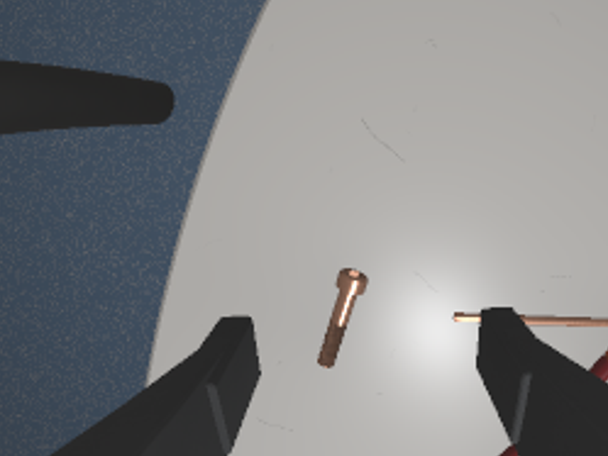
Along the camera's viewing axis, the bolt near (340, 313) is 12.8 centimetres out.
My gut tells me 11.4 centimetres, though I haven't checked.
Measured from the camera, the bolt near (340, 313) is 12.8 centimetres away.
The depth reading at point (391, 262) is 13 centimetres.
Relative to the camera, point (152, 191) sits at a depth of 87 centimetres.
